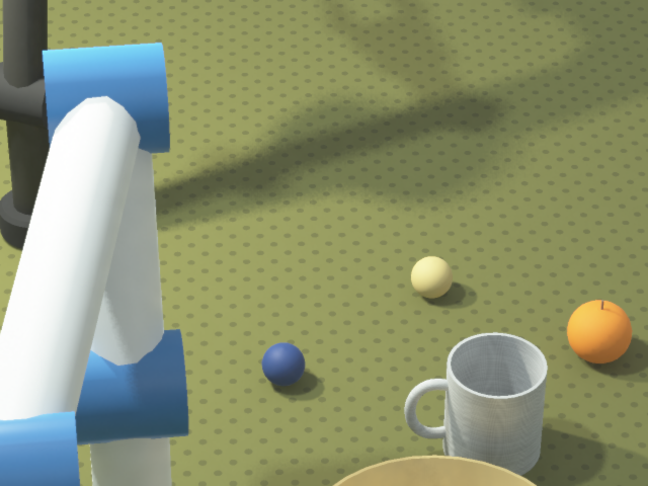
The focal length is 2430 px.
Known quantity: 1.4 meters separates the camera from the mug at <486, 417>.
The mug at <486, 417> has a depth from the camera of 1.4 meters.
